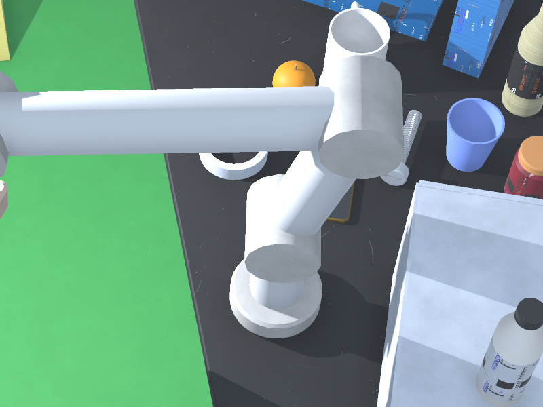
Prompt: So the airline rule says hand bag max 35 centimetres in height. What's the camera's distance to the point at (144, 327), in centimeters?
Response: 268

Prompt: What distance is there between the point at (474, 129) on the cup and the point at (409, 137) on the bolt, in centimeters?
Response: 9

